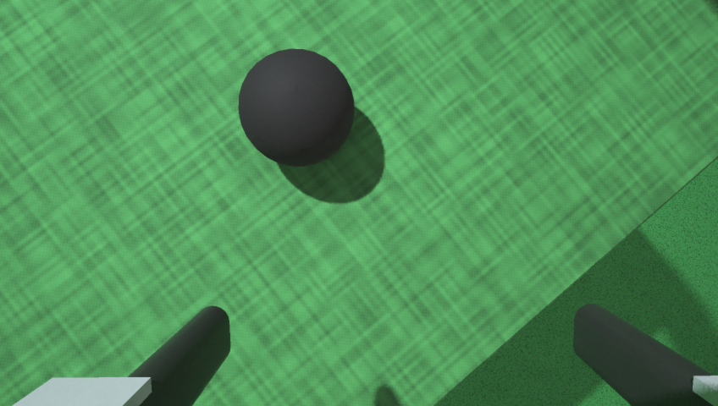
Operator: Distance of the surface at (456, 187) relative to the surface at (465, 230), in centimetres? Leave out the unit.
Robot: 2.9
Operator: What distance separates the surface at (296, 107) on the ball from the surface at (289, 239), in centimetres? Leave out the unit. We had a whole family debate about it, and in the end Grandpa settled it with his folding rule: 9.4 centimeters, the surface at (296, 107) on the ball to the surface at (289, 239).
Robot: 9.4
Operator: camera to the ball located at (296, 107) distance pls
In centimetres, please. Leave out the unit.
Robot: 20
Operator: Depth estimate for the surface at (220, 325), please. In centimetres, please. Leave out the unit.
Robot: 11.8
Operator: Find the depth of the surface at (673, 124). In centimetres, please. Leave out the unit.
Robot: 27.9
